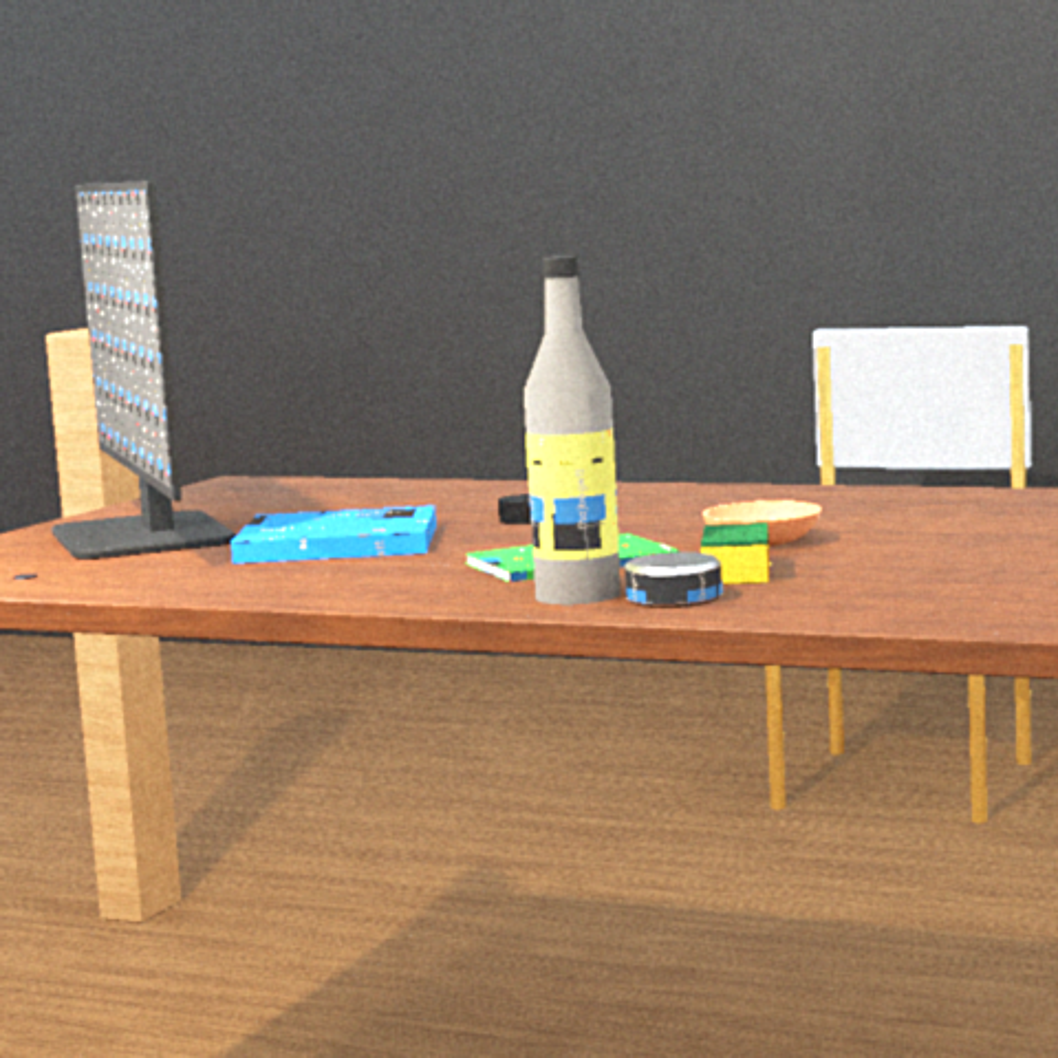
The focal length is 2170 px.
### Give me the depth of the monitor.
227 cm

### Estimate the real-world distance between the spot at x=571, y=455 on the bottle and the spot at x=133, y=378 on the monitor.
63 cm

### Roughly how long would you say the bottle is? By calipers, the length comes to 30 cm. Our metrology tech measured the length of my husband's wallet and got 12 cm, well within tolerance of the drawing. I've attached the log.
30 cm

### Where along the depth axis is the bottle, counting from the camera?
188 cm

